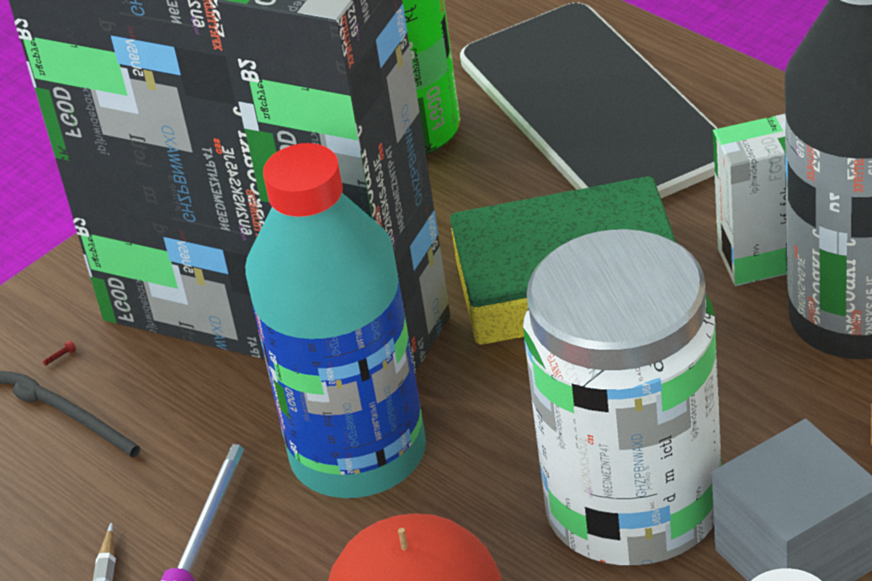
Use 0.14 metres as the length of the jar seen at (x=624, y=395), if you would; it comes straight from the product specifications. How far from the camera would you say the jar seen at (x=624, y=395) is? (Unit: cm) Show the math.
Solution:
Actual span: about 14.0 cm (your figure)
Opposite edges: (614, 230), (630, 564)
Span in pixels = sqrt((630 - 614)^2 + (564 - 230)^2) = 334 px
Focal length: about 2300 px
Depth = focal length * actual span / span in pixels = 2300 * 14.0 / 334 = 96.4 cm
